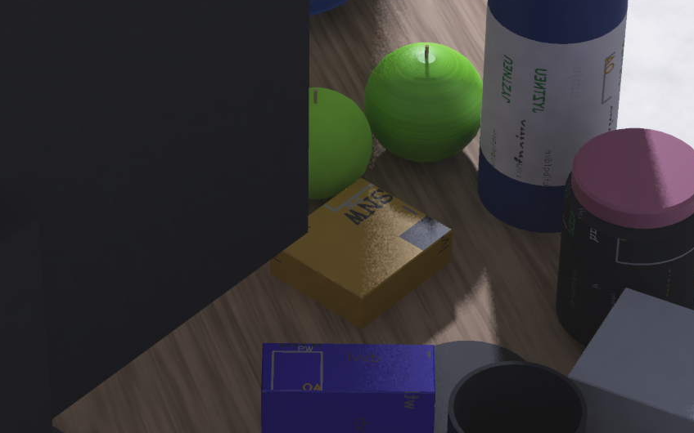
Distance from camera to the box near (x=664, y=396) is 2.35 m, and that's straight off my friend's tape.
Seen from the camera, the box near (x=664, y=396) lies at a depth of 2.35 m.
